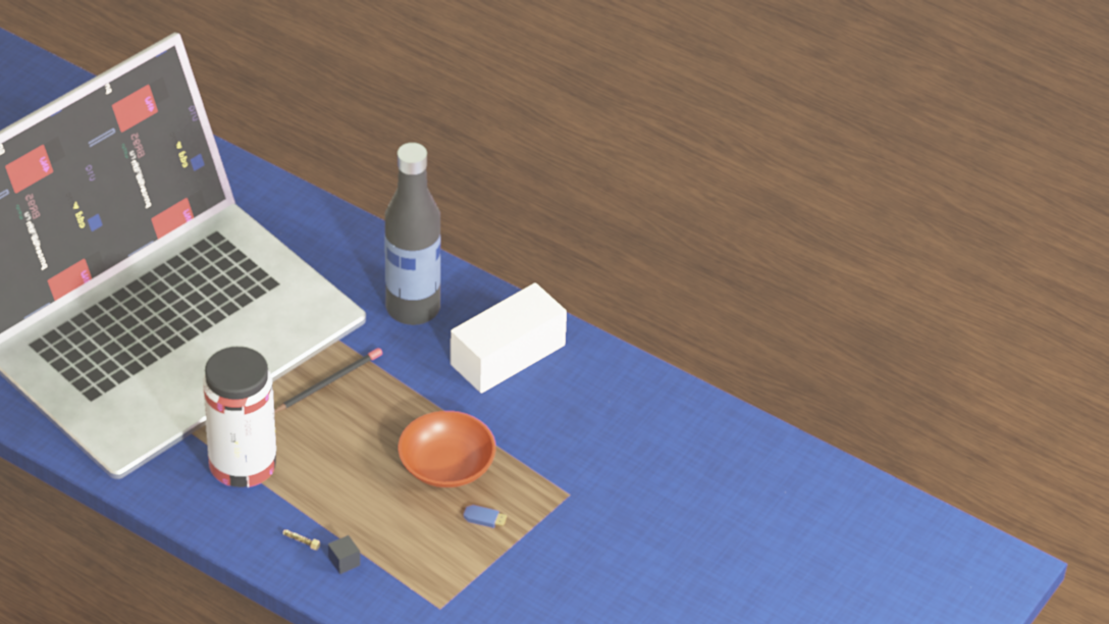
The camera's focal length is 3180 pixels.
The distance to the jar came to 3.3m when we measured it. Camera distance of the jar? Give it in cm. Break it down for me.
Depth = 330.0 cm, as given
There's nothing to calculate: the depth is 330.0 cm.
